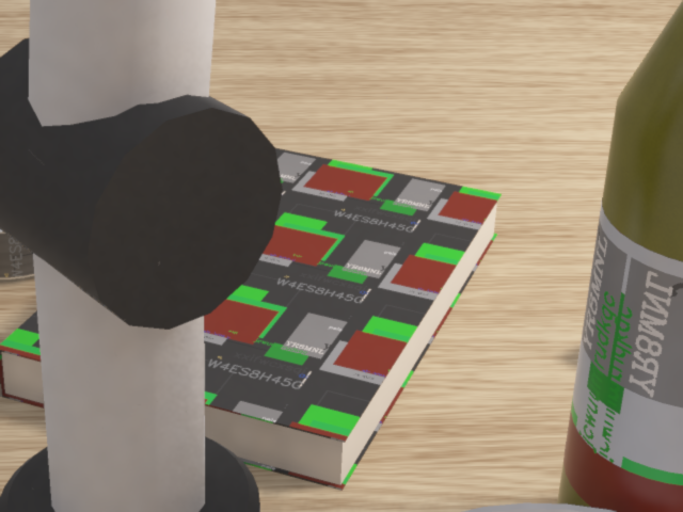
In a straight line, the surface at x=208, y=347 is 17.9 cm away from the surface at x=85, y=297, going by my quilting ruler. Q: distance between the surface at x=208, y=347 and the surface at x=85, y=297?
17.9 cm
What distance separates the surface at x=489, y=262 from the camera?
75 cm
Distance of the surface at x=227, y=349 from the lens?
62.4 cm
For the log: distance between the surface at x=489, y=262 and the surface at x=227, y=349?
18.3 cm
